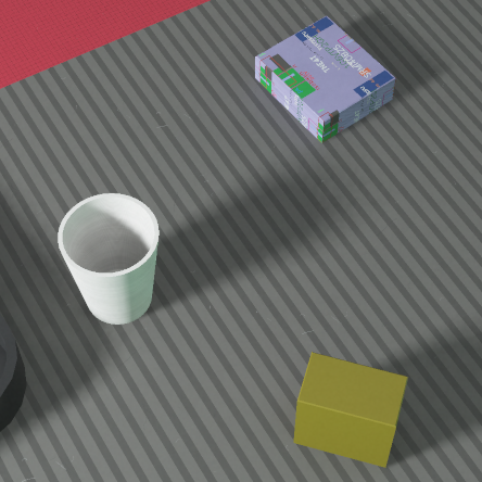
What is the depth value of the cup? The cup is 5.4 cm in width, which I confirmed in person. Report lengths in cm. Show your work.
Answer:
Actual size = 5.4 cm, as given
Endpoints: (74, 277), (157, 236)
Apparent size = √((157 − 74)² + (277 − 236)²) = 93 px
Focal length ≈ 1160 px
Depth = focal length × actual size ÷ apparent size = 1160 × 5.4 ÷ 93 = 67.4 cm
